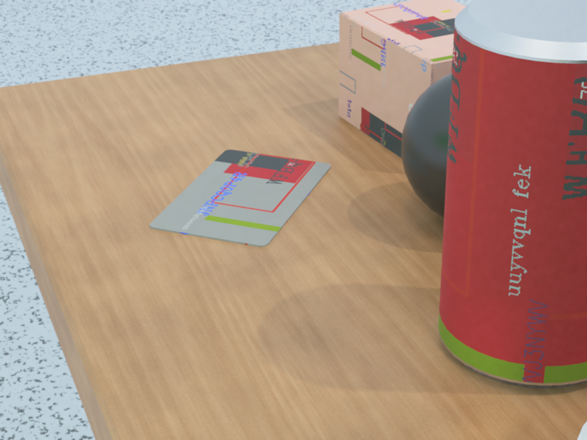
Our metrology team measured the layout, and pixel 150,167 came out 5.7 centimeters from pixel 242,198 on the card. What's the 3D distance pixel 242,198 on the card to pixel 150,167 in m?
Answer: 0.057 m.
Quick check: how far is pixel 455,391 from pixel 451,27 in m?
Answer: 0.226 m.
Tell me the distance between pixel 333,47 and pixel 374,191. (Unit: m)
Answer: 0.197 m.
